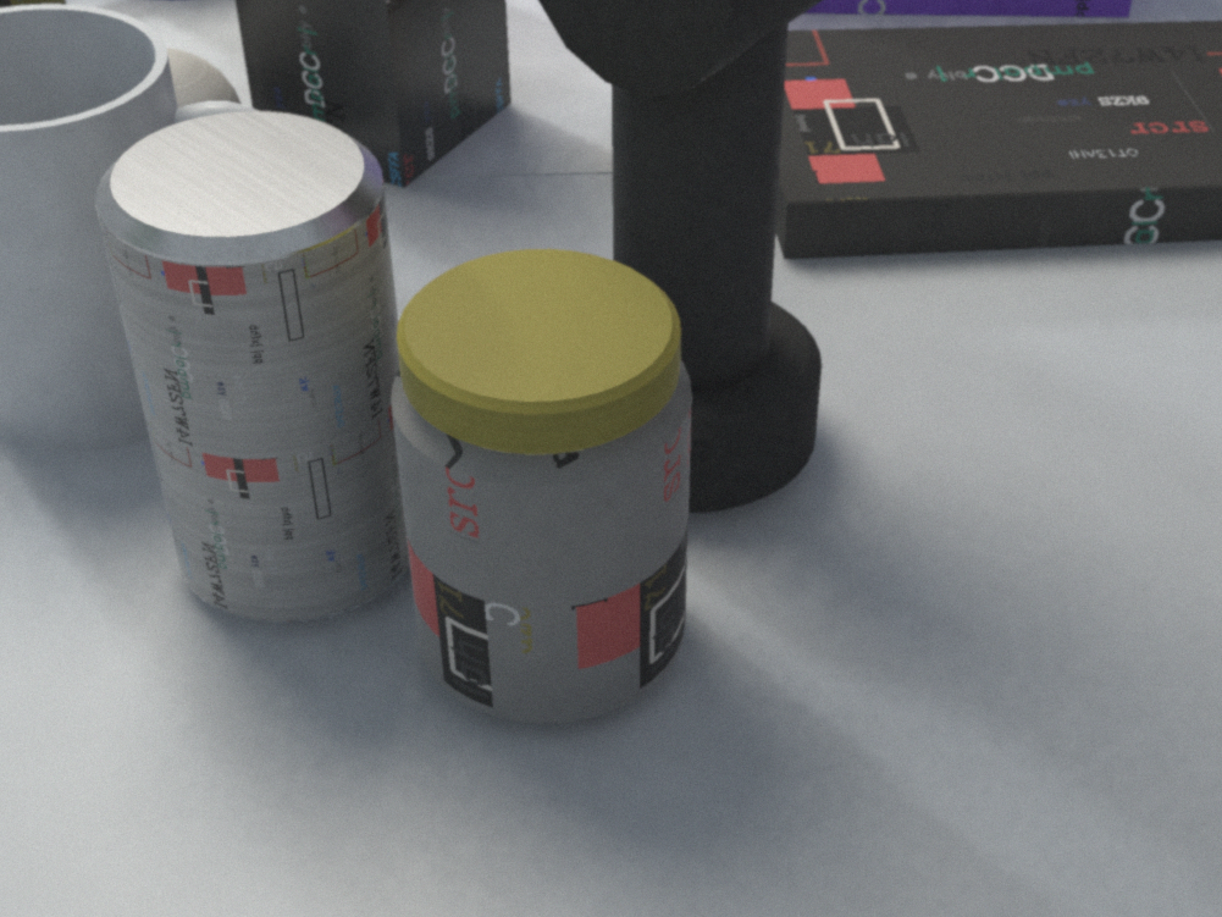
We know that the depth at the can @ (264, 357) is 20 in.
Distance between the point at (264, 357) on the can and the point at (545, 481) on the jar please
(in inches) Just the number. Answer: 3.8
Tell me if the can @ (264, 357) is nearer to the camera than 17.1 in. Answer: no
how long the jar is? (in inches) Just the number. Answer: 5.8
